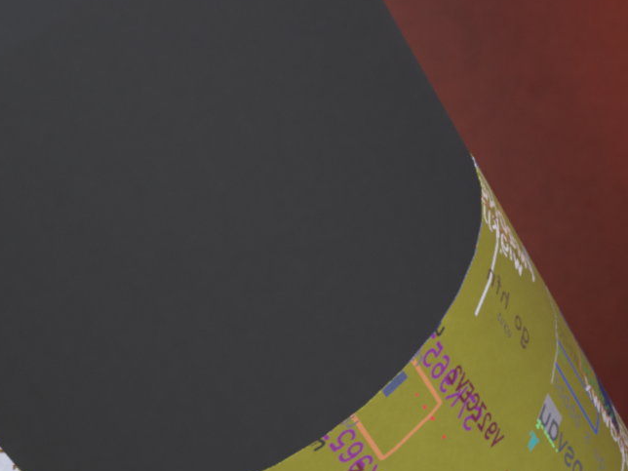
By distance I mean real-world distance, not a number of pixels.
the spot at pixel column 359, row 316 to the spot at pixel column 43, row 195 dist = 51 mm
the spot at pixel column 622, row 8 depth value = 317 mm
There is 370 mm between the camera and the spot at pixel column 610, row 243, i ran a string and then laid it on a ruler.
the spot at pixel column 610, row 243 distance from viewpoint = 370 mm
